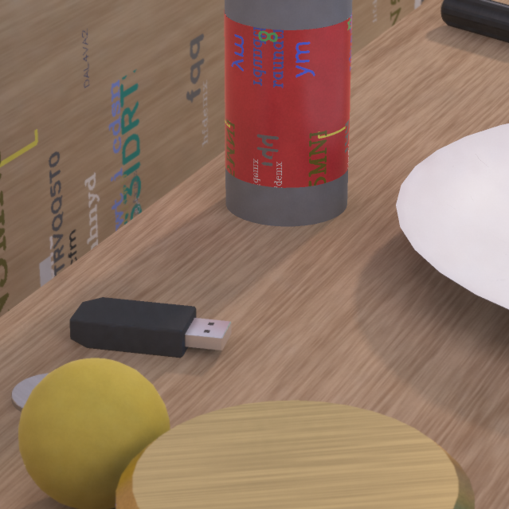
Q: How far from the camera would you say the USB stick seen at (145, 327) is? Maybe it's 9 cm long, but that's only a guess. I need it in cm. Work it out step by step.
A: Actual size: about 5.0 cm
Endpoints: (70, 320), (229, 336)
Size in the image = sqrt((229 - 70)^2 + (336 - 320)^2) = 160 px
Focal length: about 1850 px
Depth = focal length * actual size / size in the image = 1850 * 5.0 / 160 = 57.8 cm
